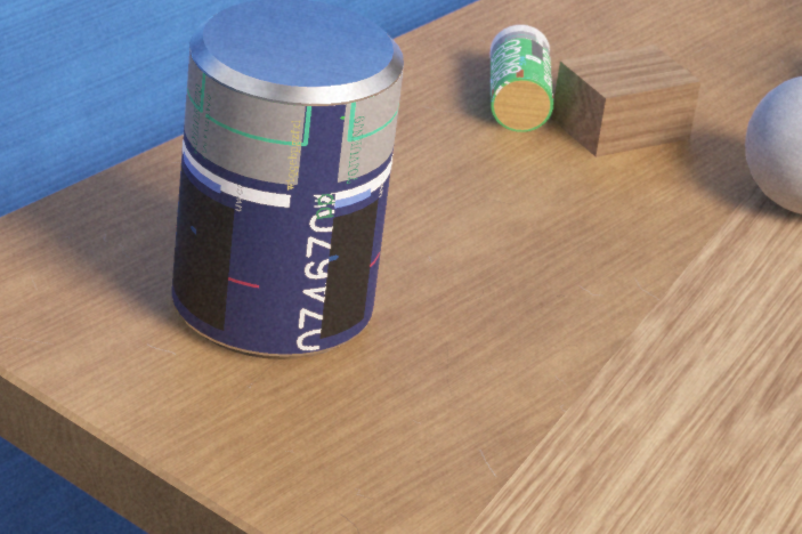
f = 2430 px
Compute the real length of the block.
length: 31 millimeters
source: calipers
31 millimeters
